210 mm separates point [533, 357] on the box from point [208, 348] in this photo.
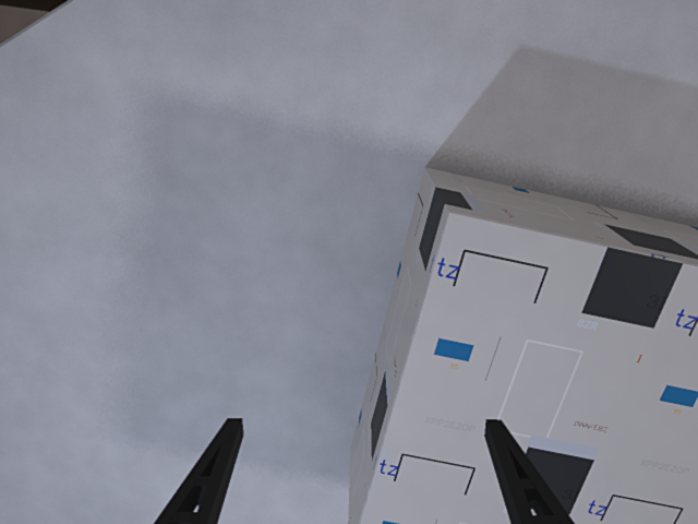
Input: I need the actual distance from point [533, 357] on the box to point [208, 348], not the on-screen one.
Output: 210 mm.
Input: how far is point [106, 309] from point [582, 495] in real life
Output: Roughly 298 mm.
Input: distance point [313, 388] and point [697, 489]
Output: Roughly 222 mm.
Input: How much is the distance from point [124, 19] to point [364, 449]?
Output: Roughly 273 mm.
